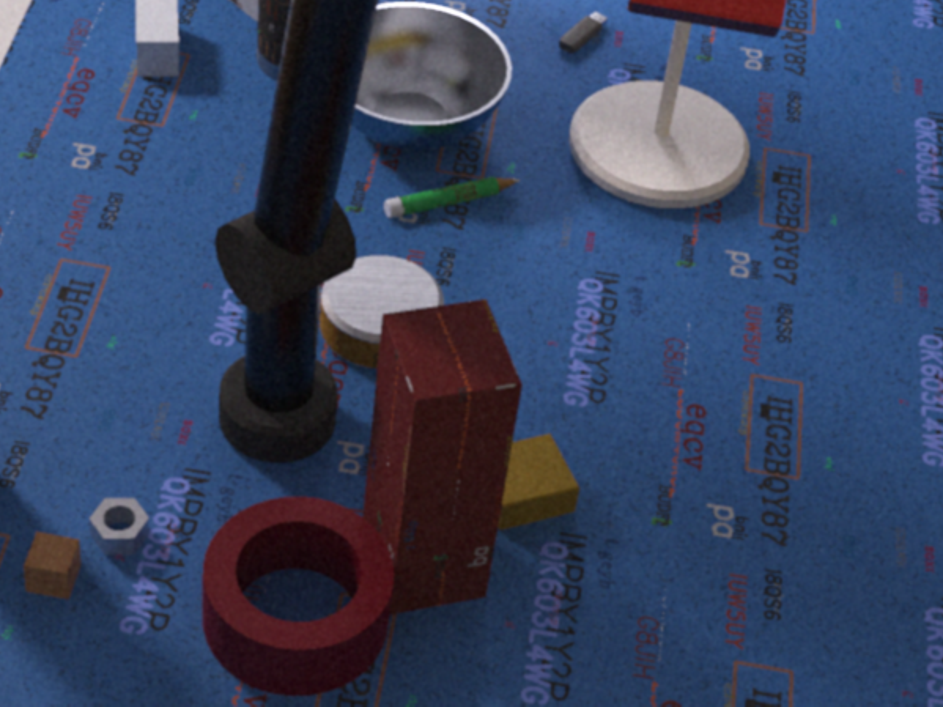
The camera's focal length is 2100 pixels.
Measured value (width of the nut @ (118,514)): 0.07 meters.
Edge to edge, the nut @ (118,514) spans 0.07 meters.
